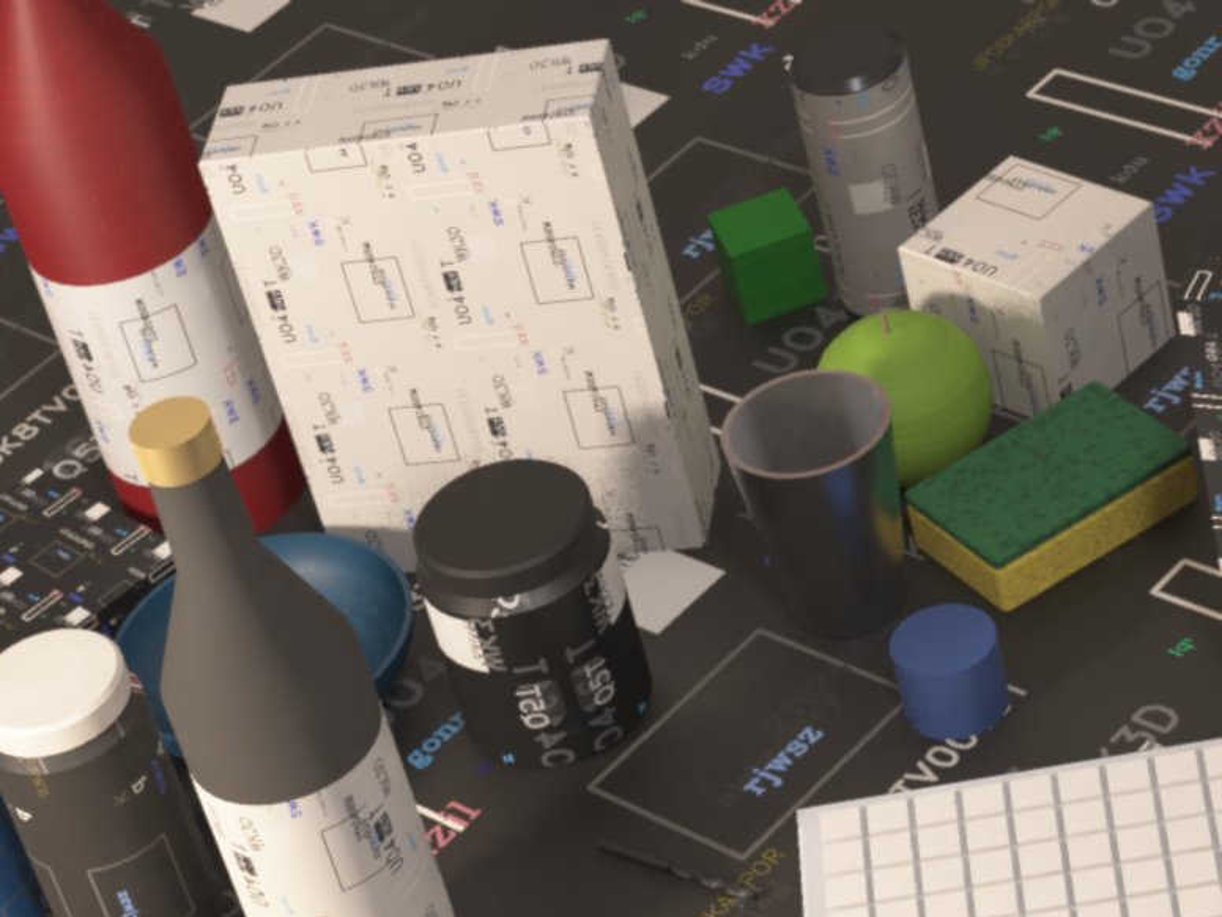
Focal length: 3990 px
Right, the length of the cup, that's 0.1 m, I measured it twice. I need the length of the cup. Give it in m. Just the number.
0.1
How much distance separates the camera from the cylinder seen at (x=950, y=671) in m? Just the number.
1.41
